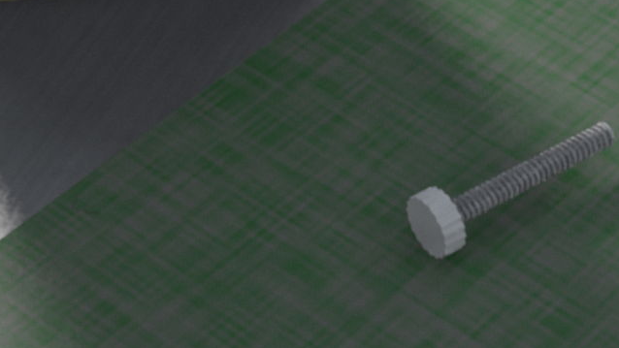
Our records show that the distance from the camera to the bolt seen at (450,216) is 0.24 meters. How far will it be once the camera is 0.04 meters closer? 0.2 meters
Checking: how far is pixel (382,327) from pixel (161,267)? 0.026 meters
